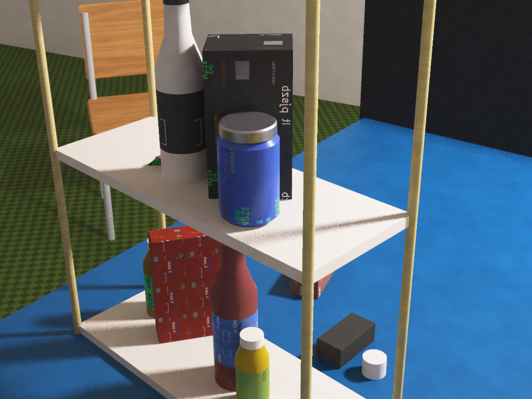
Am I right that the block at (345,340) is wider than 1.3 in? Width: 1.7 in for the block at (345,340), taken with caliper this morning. Yes
